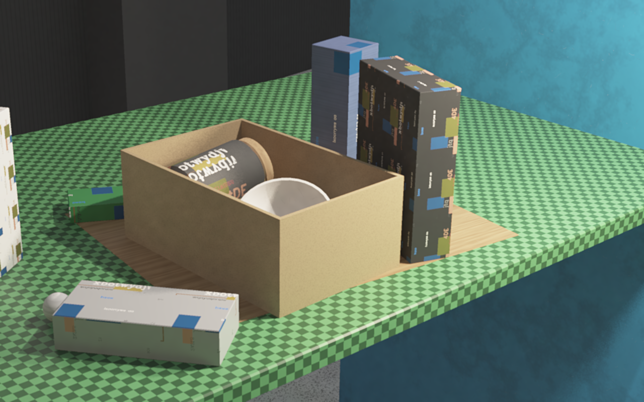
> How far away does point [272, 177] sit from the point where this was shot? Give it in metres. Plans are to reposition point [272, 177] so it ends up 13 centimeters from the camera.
1.388 meters.
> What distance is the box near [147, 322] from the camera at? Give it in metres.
1.095 meters.
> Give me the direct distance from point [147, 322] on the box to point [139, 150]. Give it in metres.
0.333 meters.
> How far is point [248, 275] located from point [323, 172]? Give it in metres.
0.217 meters.
